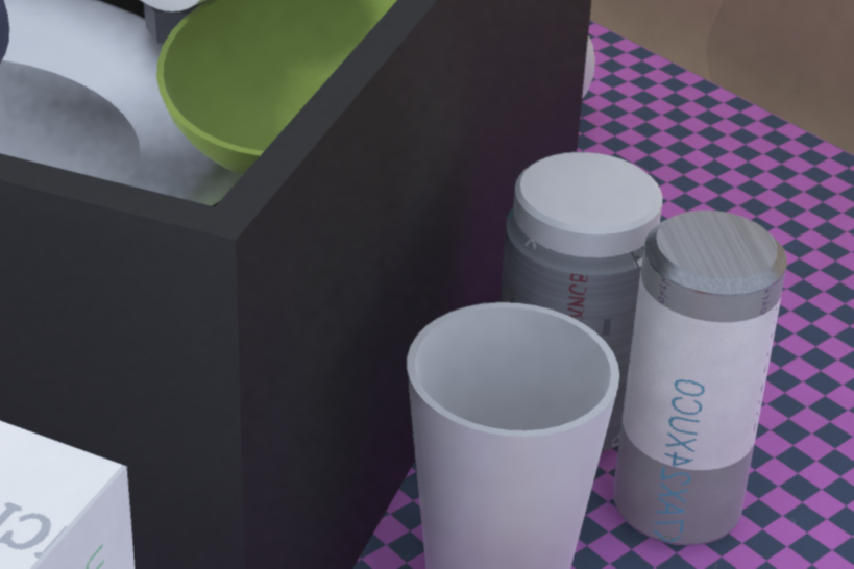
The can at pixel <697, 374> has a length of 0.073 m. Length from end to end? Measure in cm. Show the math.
Actual size ≈ 7.3 cm (given)
No estimate is needed, so the answer is 7.3 cm.
